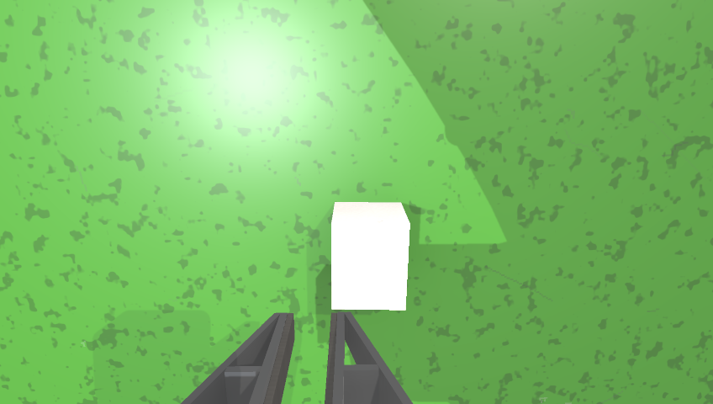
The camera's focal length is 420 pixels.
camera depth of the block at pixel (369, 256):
13.3 centimeters.
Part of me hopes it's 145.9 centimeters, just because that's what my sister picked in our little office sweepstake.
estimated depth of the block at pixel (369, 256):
13.3 centimeters.
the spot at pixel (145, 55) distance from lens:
14 centimeters.
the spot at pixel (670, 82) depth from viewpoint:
14.4 centimeters.
